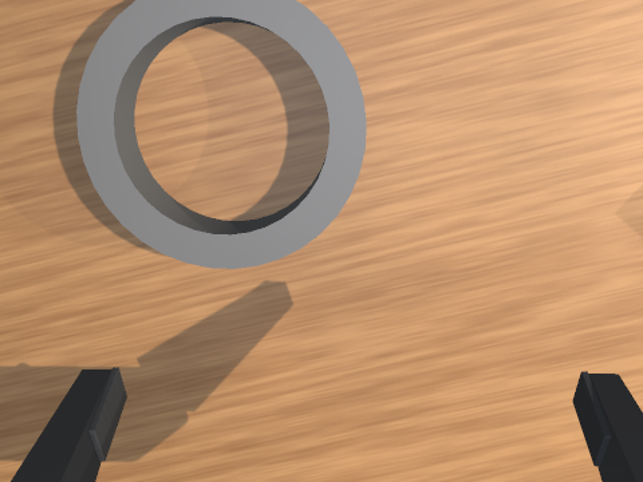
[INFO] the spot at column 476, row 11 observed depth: 25.1 cm
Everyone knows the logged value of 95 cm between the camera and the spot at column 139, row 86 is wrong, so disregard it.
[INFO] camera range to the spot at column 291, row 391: 28.9 cm
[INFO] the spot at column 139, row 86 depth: 26.2 cm
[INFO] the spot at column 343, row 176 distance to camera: 24.3 cm
